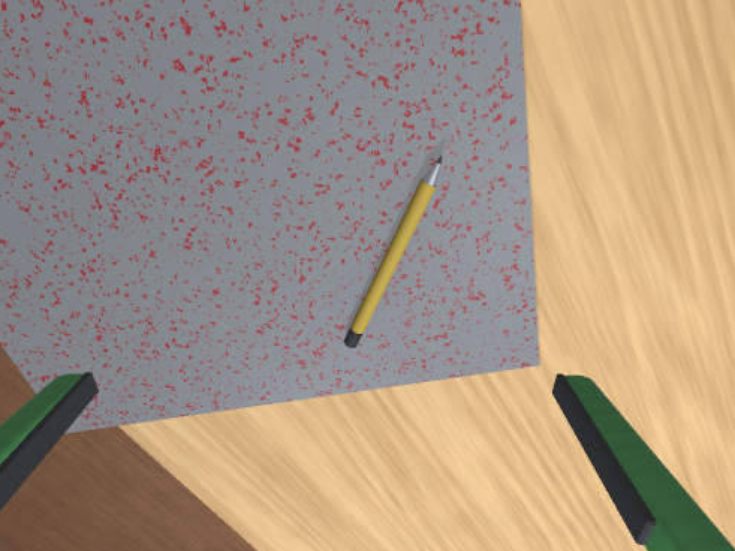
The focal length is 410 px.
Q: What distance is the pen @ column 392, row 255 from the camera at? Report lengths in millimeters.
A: 210 mm
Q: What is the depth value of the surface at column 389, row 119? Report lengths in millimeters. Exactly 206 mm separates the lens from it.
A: 206 mm
